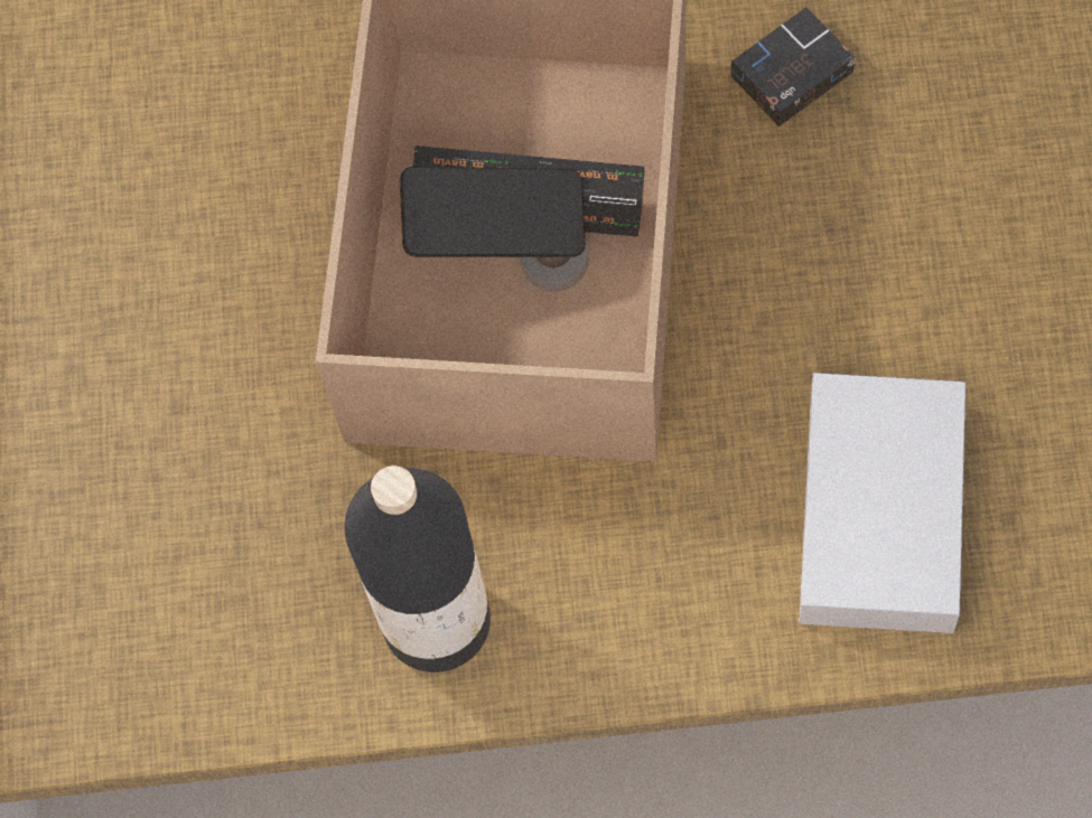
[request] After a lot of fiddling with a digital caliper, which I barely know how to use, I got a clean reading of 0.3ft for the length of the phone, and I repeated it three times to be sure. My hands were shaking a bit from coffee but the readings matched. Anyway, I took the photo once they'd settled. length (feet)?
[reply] 0.3
